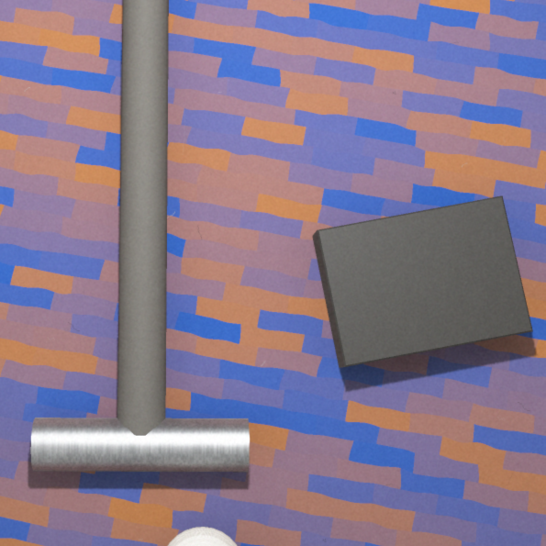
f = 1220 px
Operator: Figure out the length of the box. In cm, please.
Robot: 10 cm.
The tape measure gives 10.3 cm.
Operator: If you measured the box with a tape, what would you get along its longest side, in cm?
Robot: 10.3 cm.
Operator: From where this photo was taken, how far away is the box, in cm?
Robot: 64.1 cm.
